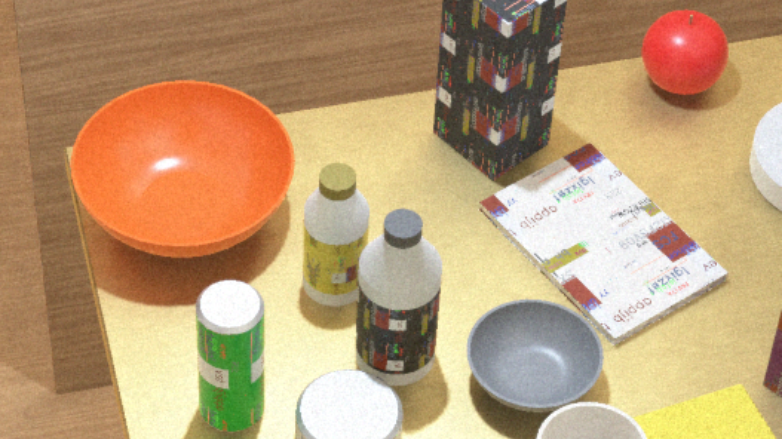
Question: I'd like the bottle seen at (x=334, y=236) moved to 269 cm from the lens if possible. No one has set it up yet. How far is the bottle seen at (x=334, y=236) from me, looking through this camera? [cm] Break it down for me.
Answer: Actual size ≈ 5.1 cm
Edges: (305, 232), (367, 235)
Apparent size = √((367 − 305)² + (235 − 232)²) = 62 px
Focal length ≈ 2420 px
Distance from the camera = focal length × actual size ÷ apparent size = 2420 × 5.1 ÷ 62 = 199.1 cm
